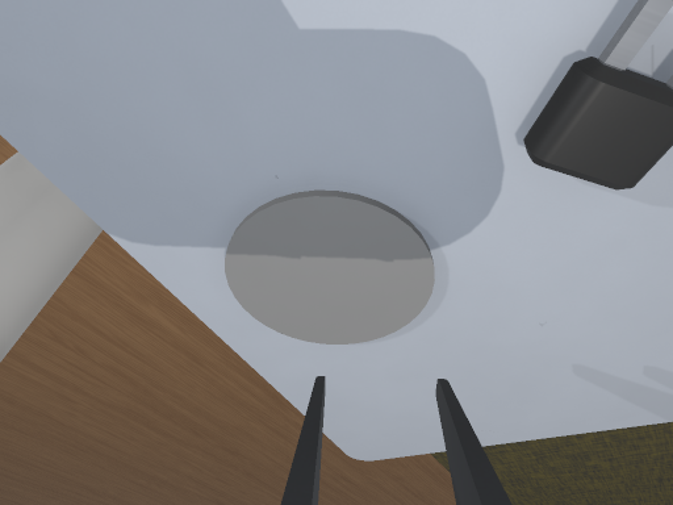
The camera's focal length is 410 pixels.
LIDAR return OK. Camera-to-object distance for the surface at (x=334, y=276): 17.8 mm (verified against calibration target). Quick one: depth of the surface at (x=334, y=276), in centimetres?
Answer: About 17.8 centimetres, going by the photo. Is 17.8 mm a typo?
